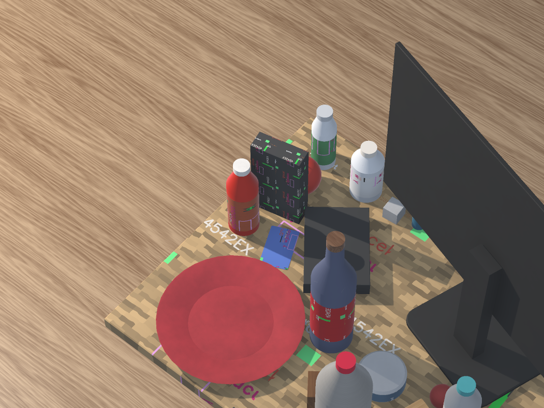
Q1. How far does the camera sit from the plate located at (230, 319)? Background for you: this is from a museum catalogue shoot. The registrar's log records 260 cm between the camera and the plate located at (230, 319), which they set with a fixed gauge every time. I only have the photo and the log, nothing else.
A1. 260 cm

